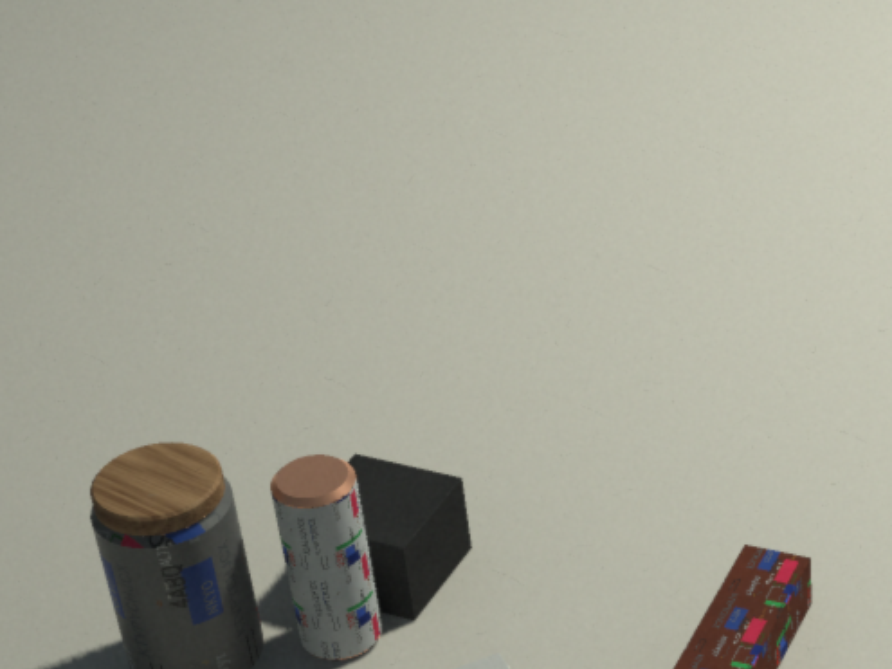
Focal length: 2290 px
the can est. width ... 0.05 m
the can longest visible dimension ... 0.14 m
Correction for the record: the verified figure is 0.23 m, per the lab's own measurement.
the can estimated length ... 0.23 m
